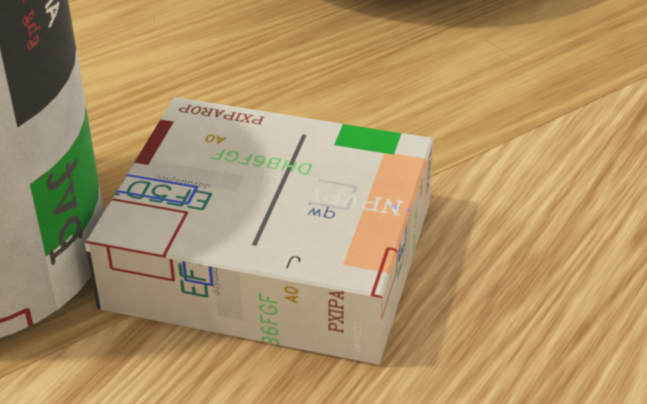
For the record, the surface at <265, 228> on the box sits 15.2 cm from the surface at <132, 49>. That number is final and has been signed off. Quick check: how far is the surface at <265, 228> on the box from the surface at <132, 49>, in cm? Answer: 15.2 cm
